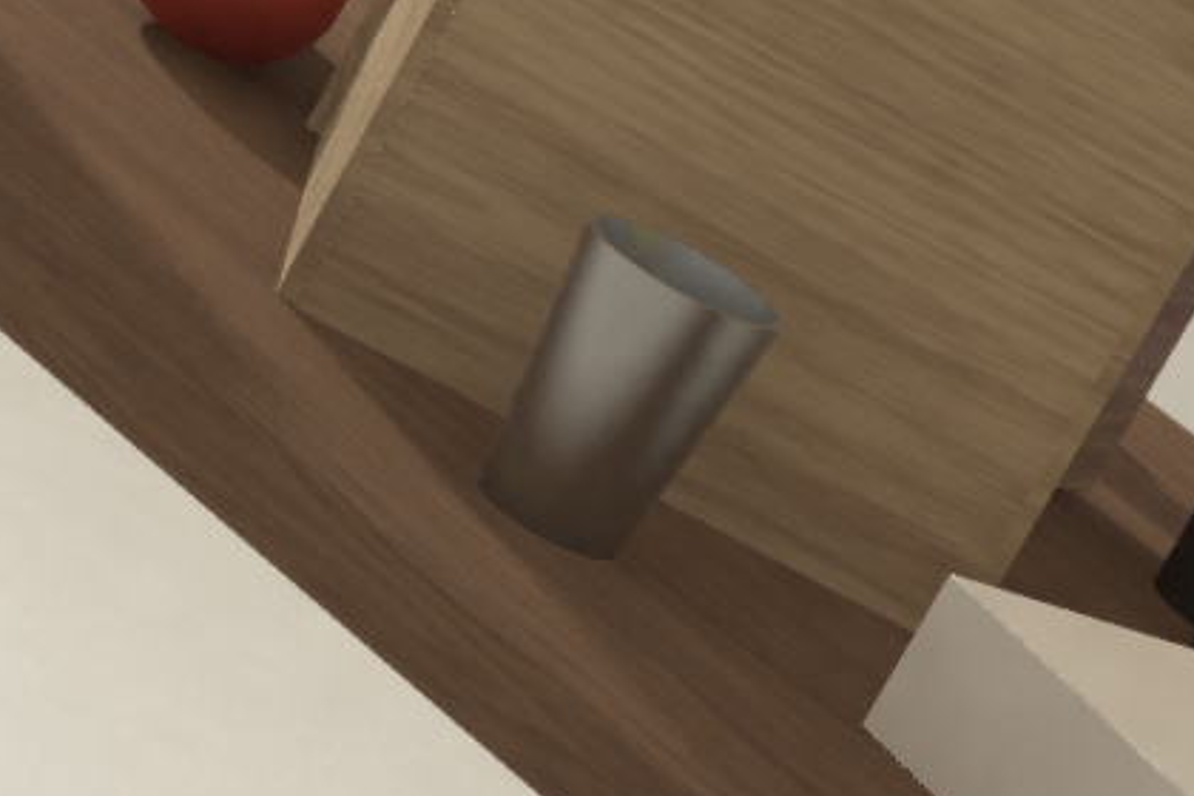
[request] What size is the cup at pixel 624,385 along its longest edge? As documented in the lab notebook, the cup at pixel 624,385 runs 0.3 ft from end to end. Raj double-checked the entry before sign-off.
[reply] 0.3 ft
